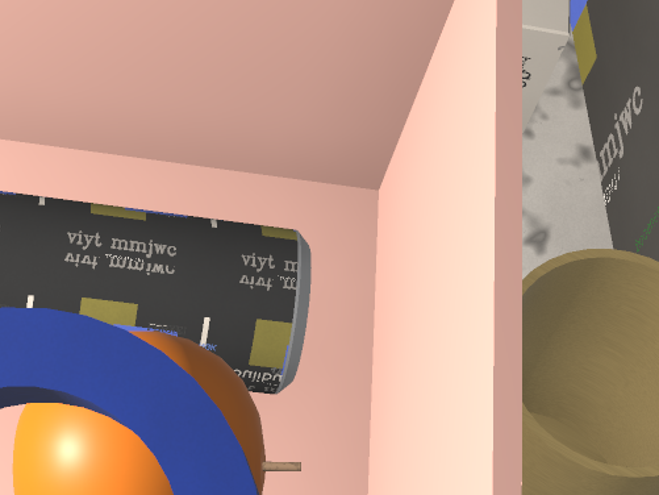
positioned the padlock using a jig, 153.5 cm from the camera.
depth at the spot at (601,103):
82.8 cm
